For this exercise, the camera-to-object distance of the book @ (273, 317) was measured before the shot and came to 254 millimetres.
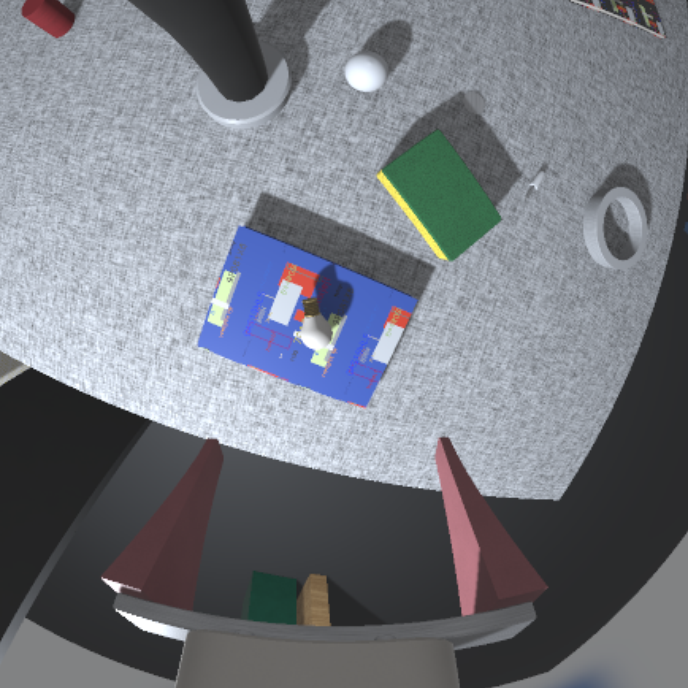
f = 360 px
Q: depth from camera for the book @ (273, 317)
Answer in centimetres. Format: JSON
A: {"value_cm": 25.4}
